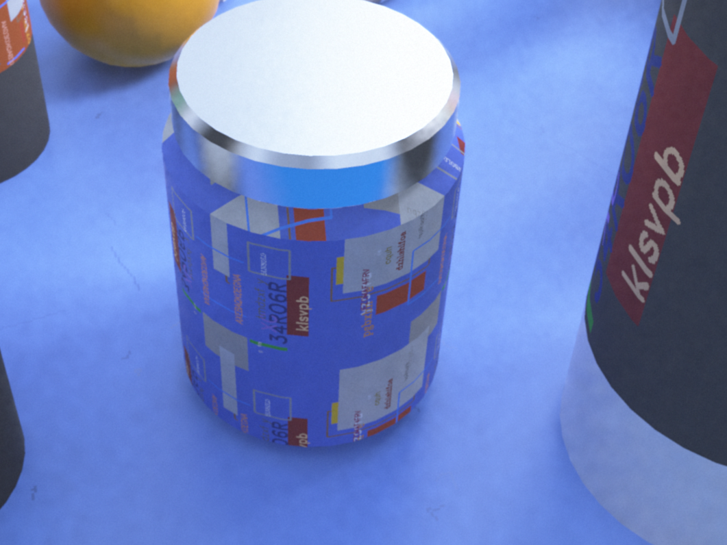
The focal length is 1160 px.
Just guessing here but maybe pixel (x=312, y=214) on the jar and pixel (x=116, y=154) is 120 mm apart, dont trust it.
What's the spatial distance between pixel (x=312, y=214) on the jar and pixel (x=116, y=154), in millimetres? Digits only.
163
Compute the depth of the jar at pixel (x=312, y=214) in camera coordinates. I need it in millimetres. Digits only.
254
